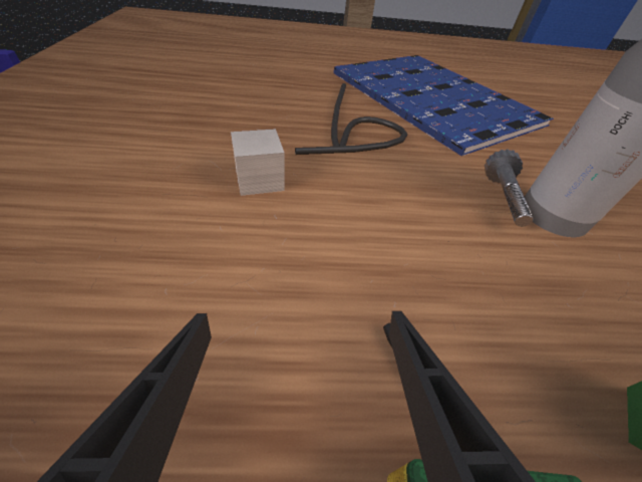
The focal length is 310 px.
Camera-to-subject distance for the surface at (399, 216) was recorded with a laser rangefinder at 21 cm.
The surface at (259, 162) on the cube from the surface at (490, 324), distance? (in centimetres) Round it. 16 cm
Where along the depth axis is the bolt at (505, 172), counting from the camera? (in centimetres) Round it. 23 cm
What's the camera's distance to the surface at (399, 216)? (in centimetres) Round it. 21 cm
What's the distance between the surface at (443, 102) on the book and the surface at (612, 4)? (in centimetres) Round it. 208 cm
